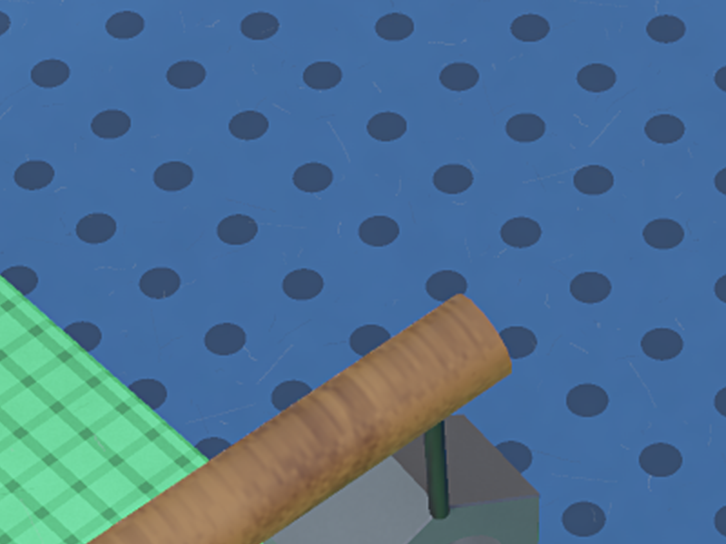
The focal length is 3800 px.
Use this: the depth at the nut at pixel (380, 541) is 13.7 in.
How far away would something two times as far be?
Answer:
Going by the figure you gave, it's 27.4 in.
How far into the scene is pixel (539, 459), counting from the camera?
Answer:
The depth is 55.4 in.
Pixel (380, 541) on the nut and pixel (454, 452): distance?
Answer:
Straight line: 0.5 in.
